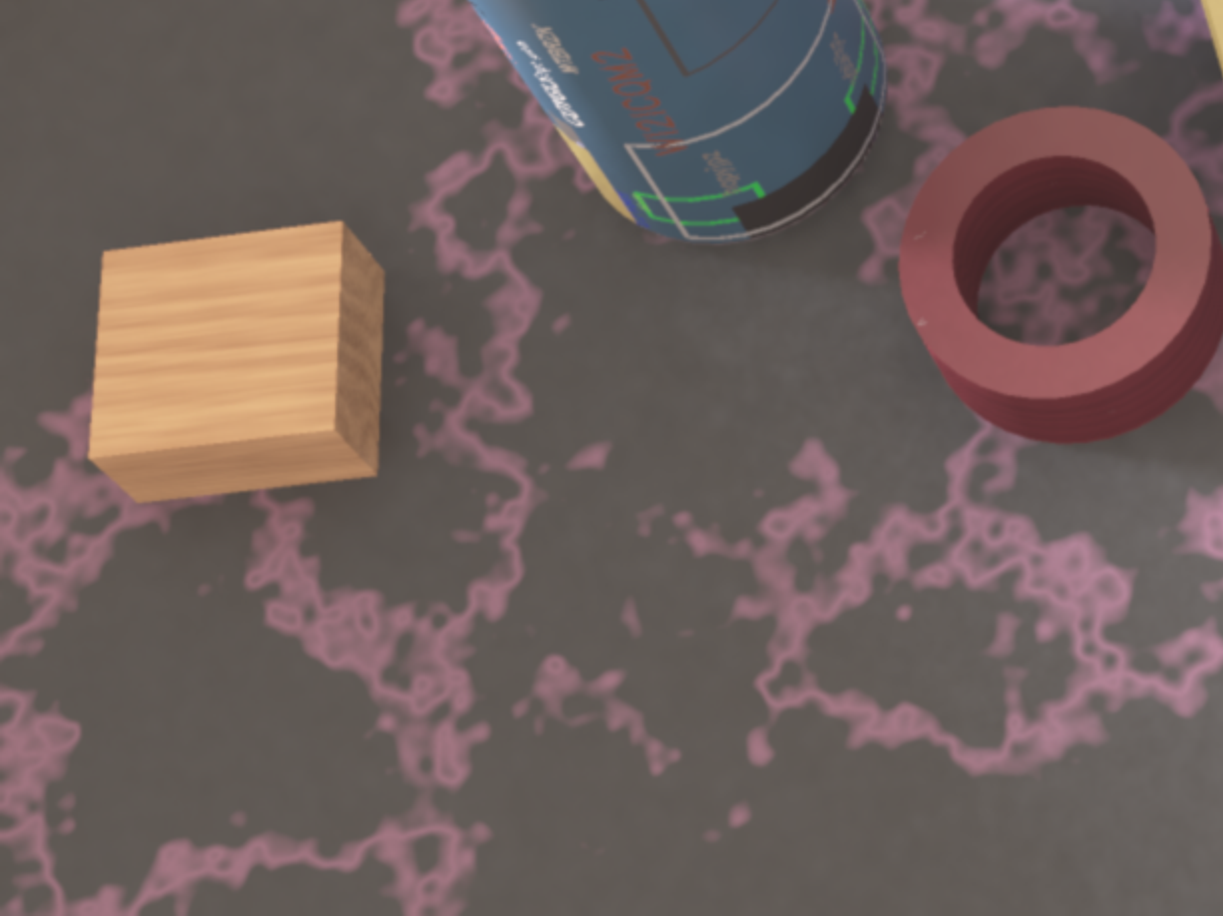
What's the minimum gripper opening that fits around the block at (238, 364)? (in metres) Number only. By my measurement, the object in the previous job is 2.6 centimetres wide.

0.046

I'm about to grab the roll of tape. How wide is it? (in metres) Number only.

0.048

